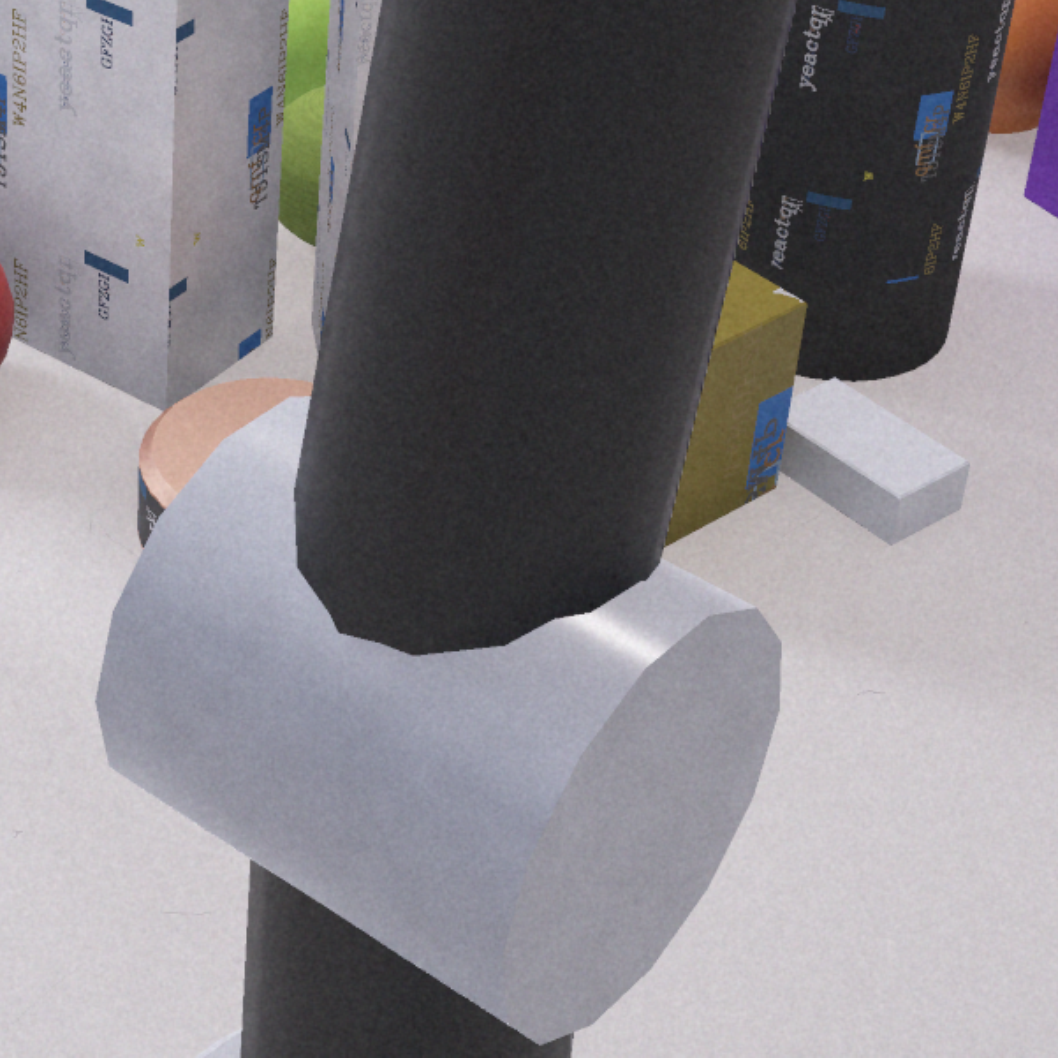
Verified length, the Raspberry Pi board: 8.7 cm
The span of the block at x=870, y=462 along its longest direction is 5.9 cm.
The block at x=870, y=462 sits 93.7 cm from the camera.
